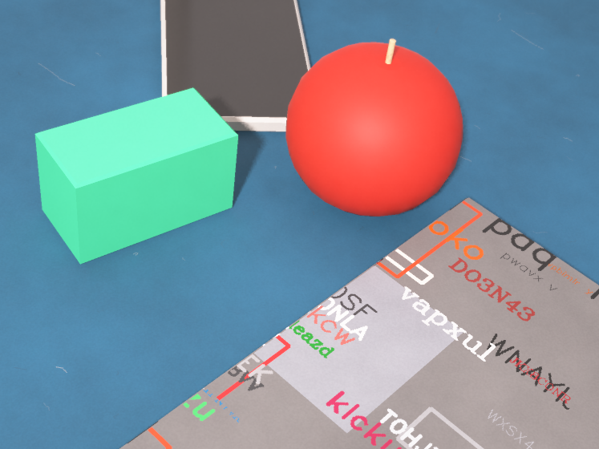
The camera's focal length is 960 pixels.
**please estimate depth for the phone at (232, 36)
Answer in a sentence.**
The camera sees the phone at (232, 36) at a depth of 0.482 m.

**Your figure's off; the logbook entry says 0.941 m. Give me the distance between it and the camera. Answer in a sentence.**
The z-distance from the camera to the phone at (232, 36) is 0.941 m.

